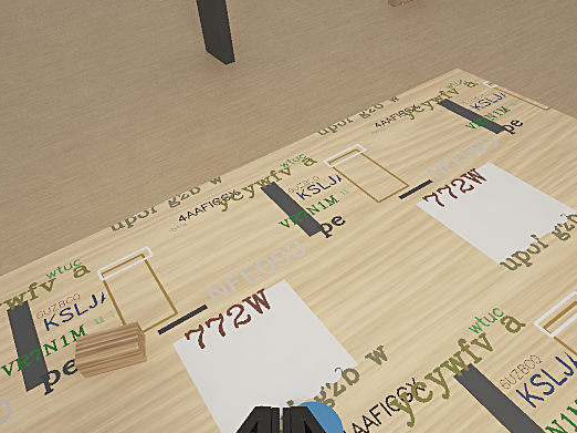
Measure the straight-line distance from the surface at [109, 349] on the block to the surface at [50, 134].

185 centimeters

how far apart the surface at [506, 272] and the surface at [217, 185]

40.7 centimeters

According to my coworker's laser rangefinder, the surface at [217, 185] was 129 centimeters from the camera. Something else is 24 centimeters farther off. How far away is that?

153 centimeters

